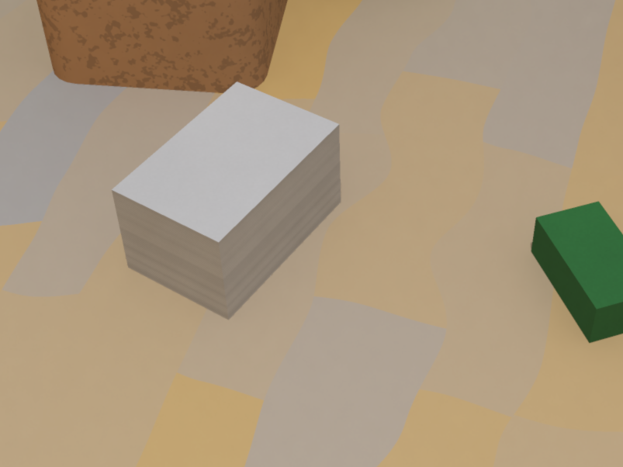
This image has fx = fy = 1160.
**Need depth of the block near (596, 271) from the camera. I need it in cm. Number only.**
32.7

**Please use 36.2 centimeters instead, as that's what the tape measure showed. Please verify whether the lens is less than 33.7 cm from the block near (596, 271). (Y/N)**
N

